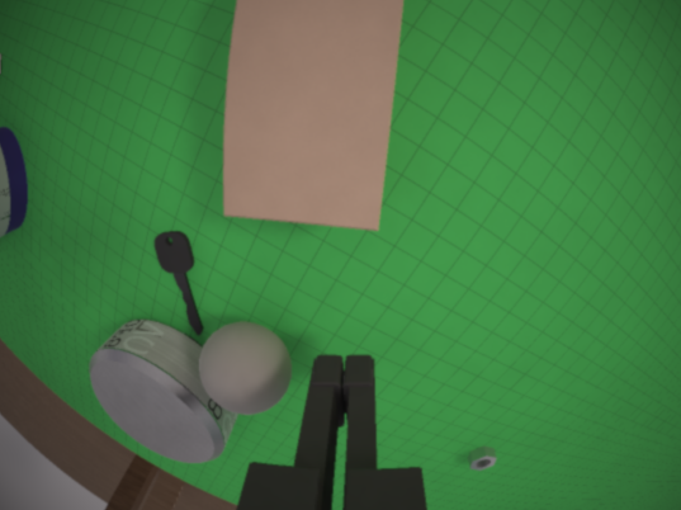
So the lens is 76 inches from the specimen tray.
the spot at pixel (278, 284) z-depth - 5.3 inches
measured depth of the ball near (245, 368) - 4.4 inches
